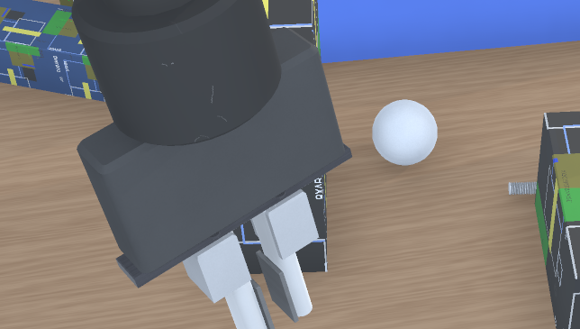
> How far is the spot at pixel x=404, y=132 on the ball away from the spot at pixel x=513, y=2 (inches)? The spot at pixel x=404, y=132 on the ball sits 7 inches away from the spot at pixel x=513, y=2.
The 3D distance between the spot at pixel x=404, y=132 on the ball and the spot at pixel x=513, y=2 comes to 7 inches.
